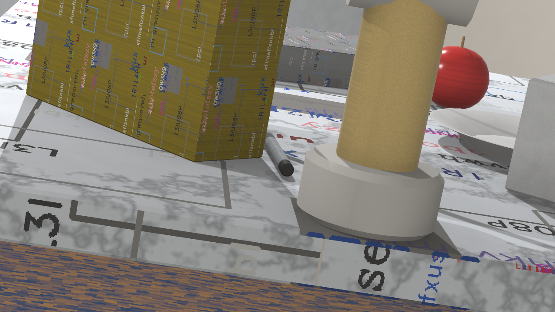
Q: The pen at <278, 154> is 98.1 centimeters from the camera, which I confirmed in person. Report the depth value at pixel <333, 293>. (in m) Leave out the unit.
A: 3.718
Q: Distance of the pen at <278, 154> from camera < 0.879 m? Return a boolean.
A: false
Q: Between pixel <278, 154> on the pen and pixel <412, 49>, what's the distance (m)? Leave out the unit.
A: 0.194
